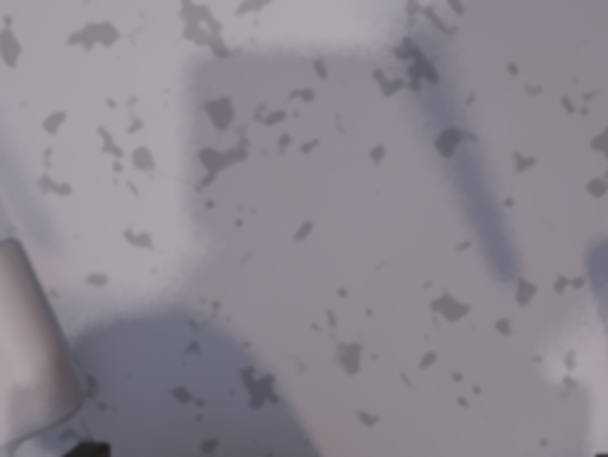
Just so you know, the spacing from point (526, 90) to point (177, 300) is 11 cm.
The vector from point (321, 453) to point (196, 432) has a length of 3.5 cm.
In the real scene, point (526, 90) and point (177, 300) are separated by 11 cm, point to point.
